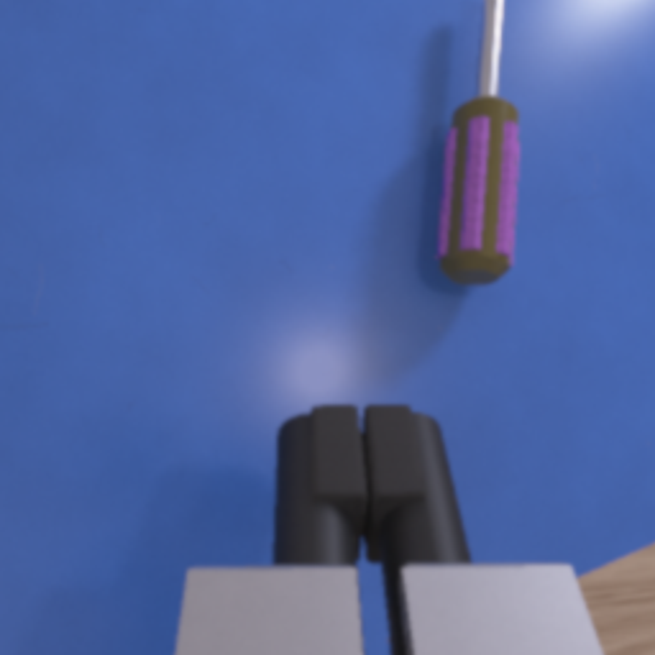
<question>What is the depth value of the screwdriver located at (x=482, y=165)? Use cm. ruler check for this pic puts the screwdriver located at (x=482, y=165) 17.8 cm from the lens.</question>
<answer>17.8 cm.</answer>
